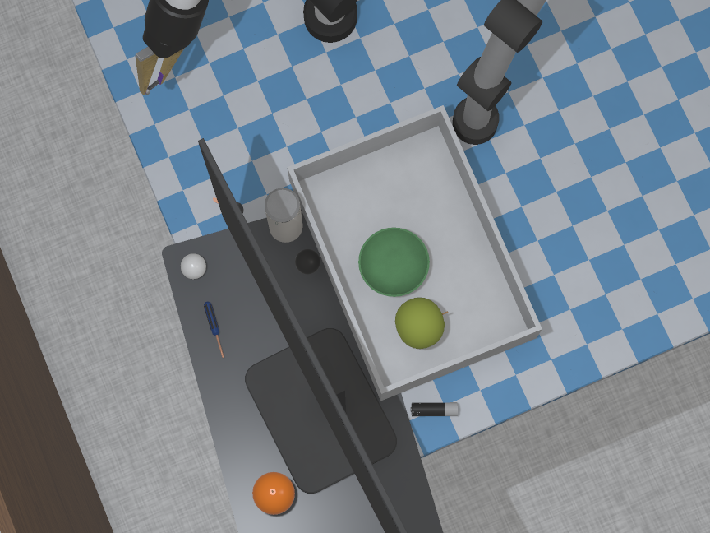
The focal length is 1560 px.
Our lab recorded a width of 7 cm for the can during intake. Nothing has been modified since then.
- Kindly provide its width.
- 7 cm
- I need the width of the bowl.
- ~15 cm
